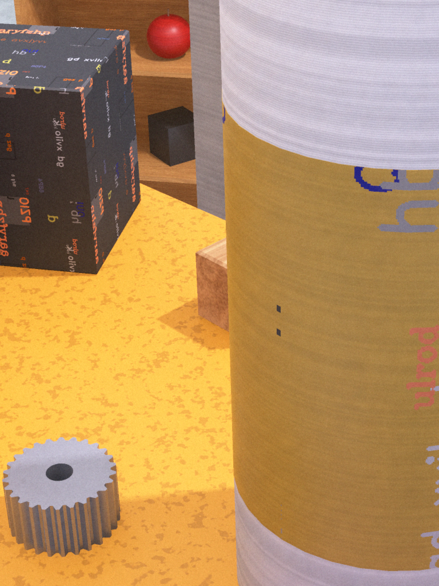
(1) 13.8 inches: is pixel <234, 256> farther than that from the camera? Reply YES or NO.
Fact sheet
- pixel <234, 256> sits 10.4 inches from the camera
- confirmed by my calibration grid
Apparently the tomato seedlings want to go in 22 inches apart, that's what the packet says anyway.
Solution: NO
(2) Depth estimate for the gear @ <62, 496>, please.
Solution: ~12.8 inches
